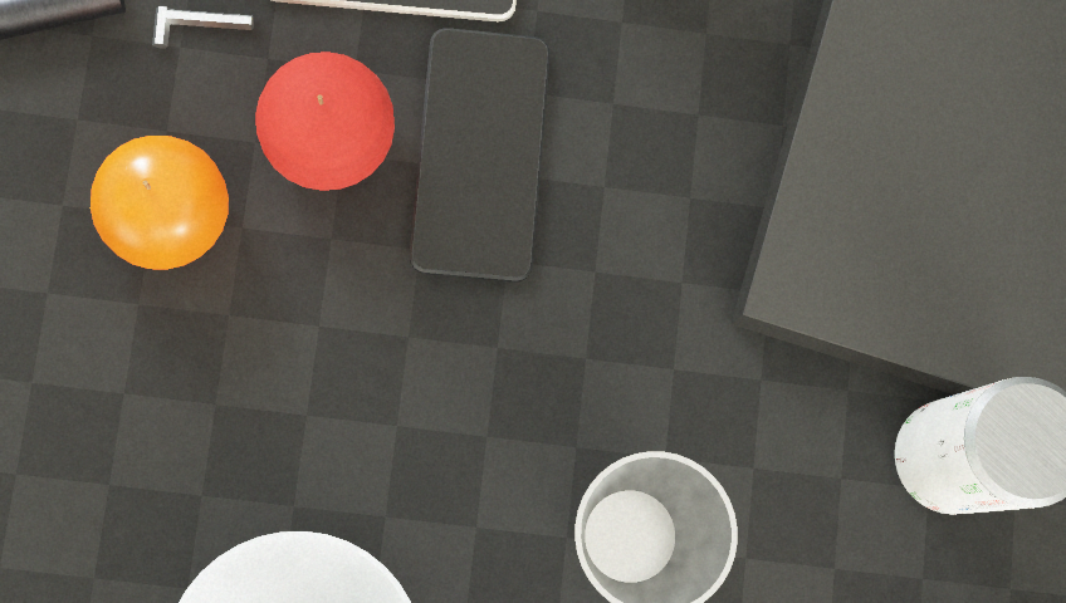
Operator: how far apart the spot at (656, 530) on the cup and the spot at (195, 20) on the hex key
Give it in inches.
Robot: approx. 15.7 in
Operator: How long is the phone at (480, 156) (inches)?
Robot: approx. 5.8 in
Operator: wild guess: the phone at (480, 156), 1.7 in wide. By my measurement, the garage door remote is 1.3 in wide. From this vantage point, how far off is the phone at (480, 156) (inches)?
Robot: approx. 34.2 in
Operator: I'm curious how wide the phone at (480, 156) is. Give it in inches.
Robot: approx. 2.8 in
